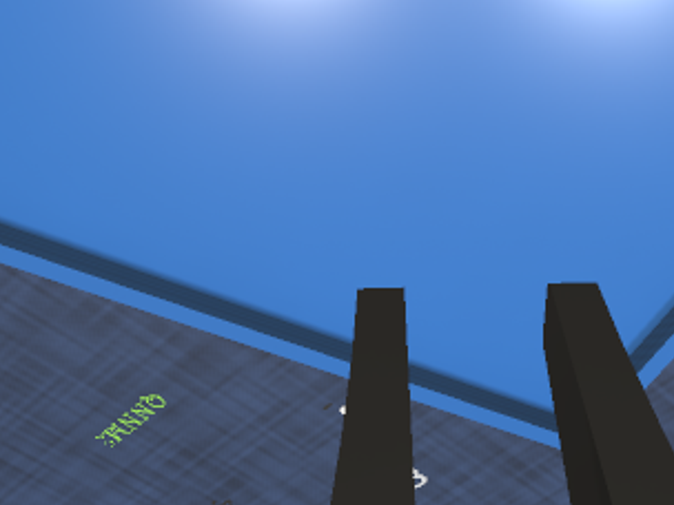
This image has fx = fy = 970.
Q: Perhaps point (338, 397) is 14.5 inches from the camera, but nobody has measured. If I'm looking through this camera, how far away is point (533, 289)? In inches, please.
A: Approx. 10 inches.
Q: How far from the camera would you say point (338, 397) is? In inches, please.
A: Approx. 11.2 inches.
